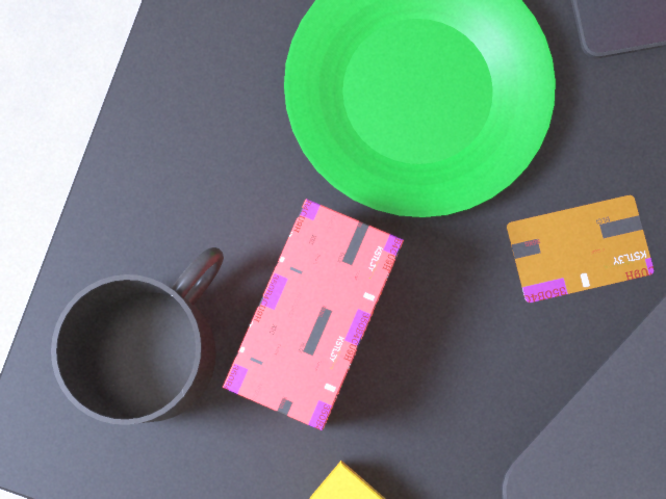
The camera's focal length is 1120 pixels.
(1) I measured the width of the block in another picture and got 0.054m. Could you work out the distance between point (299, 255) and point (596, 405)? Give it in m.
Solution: 0.22m
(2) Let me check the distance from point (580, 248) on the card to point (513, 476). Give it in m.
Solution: 0.15m
